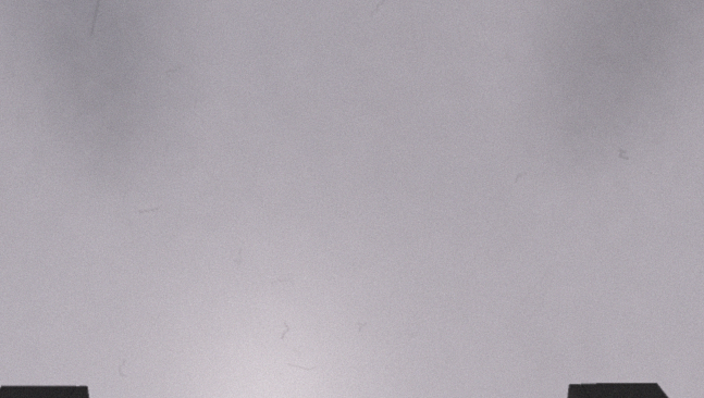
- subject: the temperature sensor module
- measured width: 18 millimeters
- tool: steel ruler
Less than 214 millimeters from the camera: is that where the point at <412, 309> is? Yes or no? Yes.
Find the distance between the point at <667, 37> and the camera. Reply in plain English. Relative to the camera, the point at <667, 37> sits at a depth of 154 millimeters.
